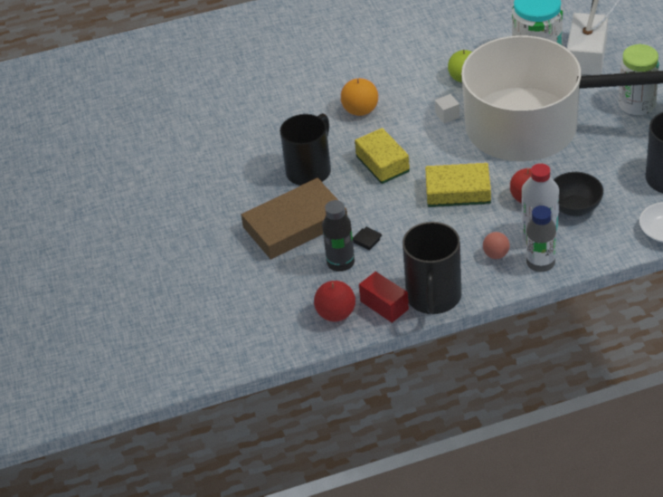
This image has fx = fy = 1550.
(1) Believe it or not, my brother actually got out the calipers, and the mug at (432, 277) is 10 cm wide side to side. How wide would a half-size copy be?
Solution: 5 cm
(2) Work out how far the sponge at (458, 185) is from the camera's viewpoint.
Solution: 300 cm
